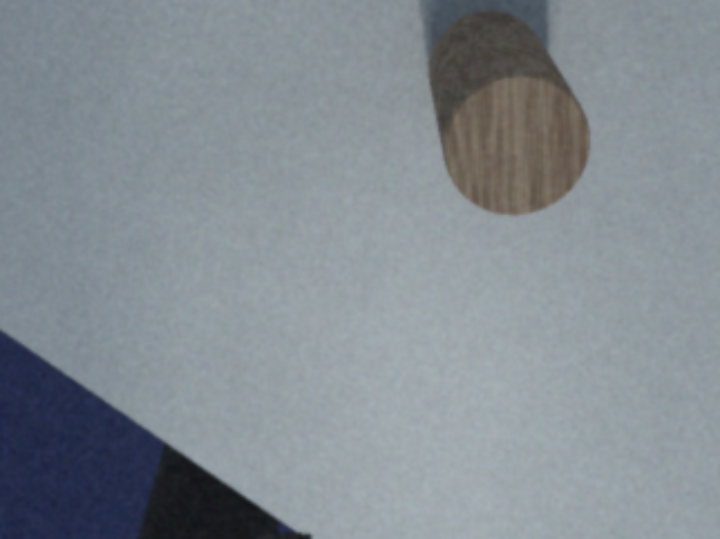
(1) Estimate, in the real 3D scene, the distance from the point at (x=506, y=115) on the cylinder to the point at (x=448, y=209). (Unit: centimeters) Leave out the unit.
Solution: 8.7
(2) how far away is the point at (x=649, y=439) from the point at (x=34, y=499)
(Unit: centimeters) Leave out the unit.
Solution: 98.6
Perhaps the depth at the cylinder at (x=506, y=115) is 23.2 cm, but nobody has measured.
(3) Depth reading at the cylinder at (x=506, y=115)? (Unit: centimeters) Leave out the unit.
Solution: 22.9
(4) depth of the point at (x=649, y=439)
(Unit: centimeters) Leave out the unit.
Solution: 35.9
